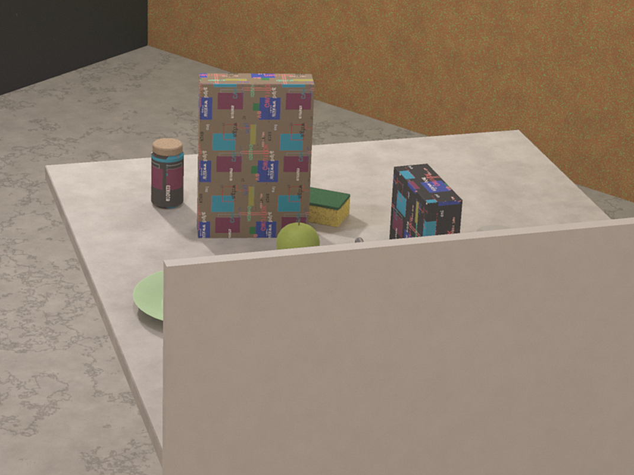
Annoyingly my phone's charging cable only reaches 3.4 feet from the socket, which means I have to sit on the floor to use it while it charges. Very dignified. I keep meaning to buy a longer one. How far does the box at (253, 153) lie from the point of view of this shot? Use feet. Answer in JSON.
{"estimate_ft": 10.7}
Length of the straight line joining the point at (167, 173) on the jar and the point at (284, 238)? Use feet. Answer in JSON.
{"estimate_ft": 1}
